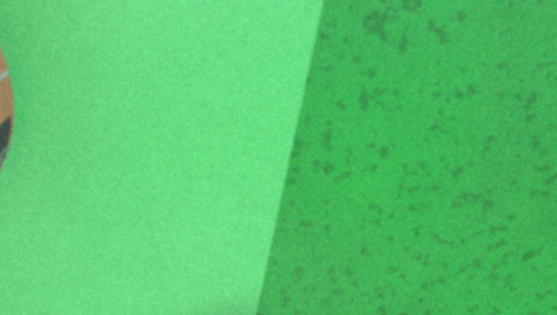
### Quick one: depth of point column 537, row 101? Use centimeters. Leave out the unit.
13

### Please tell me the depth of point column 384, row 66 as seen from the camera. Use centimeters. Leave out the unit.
12.7

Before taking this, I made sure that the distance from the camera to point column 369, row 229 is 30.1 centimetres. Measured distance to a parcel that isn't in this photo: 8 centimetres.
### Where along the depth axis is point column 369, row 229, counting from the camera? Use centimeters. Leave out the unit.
30.1

